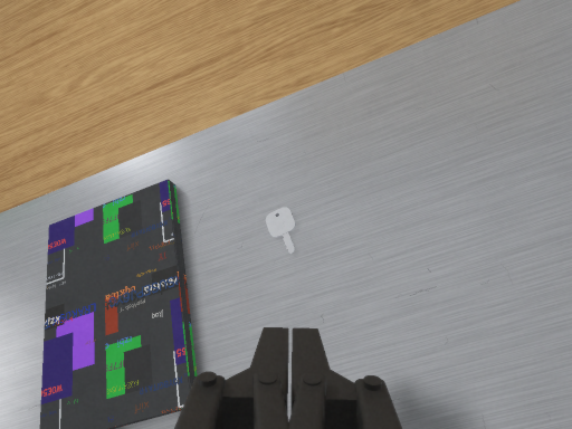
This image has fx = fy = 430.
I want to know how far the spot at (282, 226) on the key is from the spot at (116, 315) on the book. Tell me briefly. 185mm
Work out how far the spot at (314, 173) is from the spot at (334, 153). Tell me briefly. Roughly 29mm in a straight line.
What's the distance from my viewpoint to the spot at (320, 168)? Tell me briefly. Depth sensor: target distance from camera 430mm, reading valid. 430mm.
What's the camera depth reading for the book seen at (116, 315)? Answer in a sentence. It's 420mm away.
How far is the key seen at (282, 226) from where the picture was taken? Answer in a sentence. The depth is 415mm.
